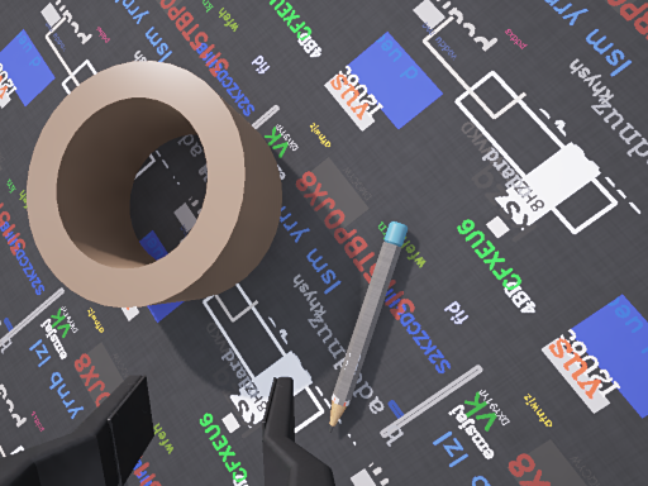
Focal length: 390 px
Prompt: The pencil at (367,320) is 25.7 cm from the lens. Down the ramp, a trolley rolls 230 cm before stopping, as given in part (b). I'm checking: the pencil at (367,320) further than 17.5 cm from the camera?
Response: Yep

